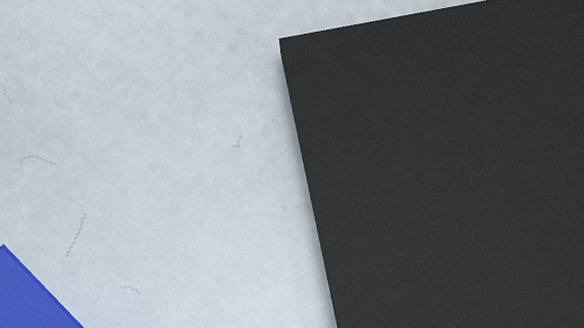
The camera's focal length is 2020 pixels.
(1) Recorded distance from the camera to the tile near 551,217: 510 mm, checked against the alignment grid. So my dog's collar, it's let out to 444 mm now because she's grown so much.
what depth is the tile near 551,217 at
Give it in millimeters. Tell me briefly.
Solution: That's given as 510 mm.
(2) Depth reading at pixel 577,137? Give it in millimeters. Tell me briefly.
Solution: The depth is 519 mm.
